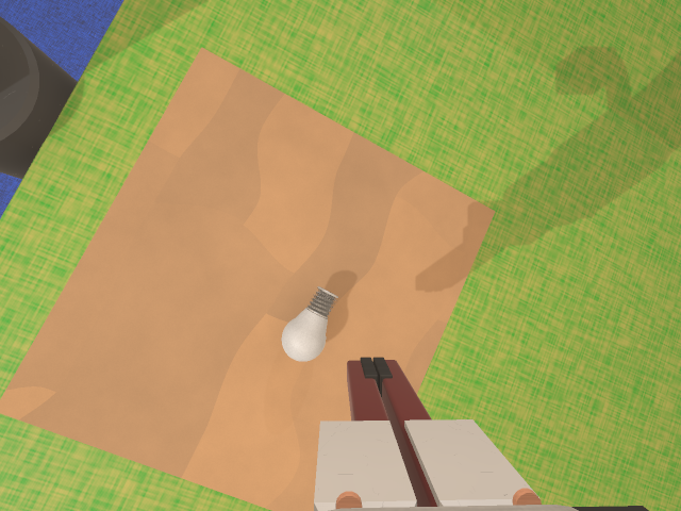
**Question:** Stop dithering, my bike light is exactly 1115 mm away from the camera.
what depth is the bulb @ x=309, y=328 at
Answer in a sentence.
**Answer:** I'd estimate 197 mm.

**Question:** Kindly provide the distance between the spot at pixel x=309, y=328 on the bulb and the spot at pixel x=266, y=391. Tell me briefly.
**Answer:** Roughly 63 mm in a straight line.

